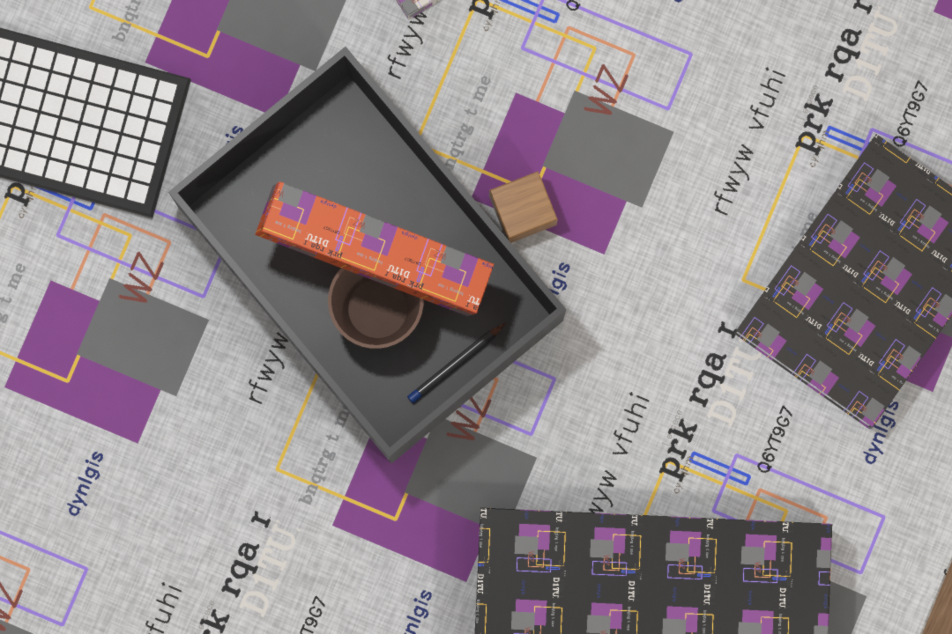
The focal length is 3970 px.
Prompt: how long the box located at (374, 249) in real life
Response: roughly 20 cm

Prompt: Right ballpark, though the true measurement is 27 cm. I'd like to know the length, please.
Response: 27 cm

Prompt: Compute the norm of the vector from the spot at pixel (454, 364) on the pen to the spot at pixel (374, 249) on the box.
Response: roughly 22 cm

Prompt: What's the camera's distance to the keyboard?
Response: roughly 470 cm

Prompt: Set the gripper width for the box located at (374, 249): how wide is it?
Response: roughly 7 cm

